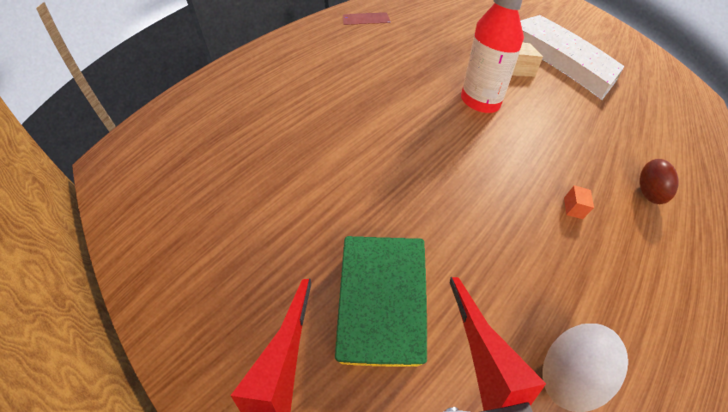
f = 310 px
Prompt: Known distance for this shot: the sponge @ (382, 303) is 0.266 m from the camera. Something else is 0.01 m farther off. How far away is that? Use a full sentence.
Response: That would be 0.276 m.

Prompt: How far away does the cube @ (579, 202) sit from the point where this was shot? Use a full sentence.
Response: Measured from the camera, the cube @ (579, 202) is 0.335 m away.

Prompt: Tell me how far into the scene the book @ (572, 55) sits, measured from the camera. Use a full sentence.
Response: The camera is separated from the book @ (572, 55) by 0.529 m.

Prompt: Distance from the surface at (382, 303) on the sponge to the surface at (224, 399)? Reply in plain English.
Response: Straight-line distance, the surface at (382, 303) on the sponge to the surface at (224, 399): 0.194 m.

